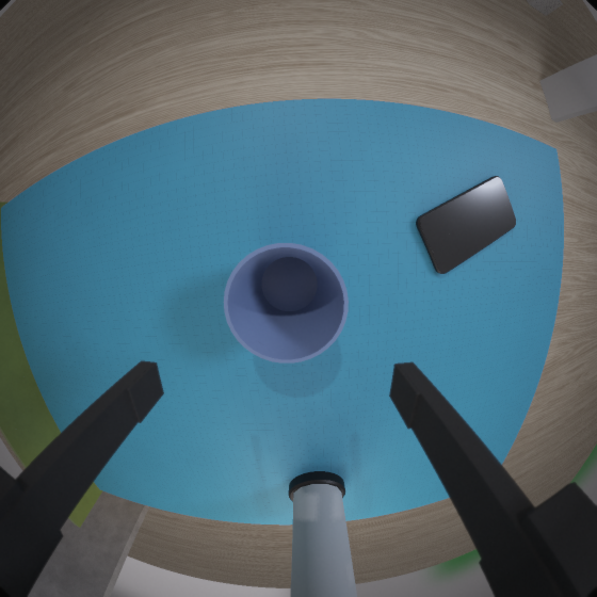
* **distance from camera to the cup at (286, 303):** 25.9 centimetres
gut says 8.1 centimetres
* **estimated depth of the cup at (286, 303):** 25.9 centimetres
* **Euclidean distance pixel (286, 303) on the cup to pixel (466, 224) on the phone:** 21.6 centimetres
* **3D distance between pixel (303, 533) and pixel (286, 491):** 11.9 centimetres
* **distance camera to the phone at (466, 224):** 23.4 centimetres
